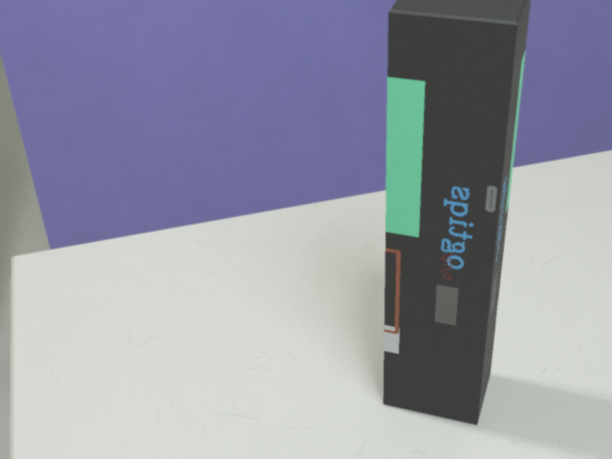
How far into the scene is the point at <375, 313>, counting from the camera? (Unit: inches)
Measured from the camera, the point at <375, 313> is 18.7 inches away.
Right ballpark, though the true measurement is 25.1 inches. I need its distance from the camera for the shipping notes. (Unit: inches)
Measured from the camera, the point at <375, 313> is 25.1 inches away.
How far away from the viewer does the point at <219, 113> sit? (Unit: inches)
Measured from the camera, the point at <219, 113> is 44.2 inches away.
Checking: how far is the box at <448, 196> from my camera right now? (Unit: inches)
The camera depth at the box at <448, 196> is 18.3 inches.
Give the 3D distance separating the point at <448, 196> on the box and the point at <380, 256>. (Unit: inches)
Measured in 3D, the distance from the point at <448, 196> on the box to the point at <380, 256> is 8.9 inches.
